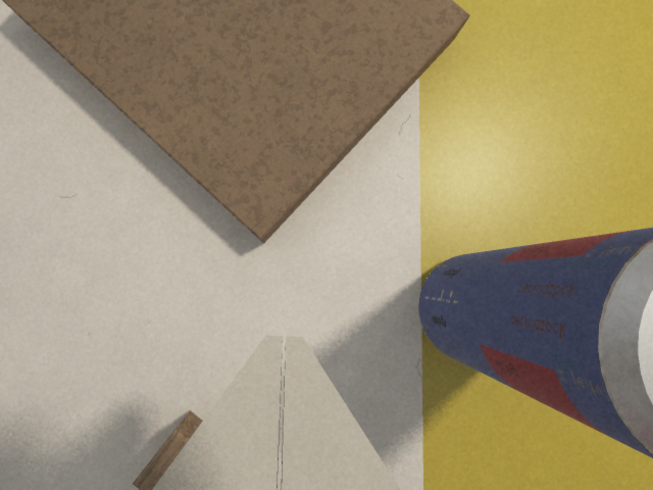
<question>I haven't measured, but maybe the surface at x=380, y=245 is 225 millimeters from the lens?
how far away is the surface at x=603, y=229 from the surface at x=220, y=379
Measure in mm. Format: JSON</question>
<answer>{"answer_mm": 208}</answer>
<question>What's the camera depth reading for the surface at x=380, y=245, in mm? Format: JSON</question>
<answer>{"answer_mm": 221}</answer>
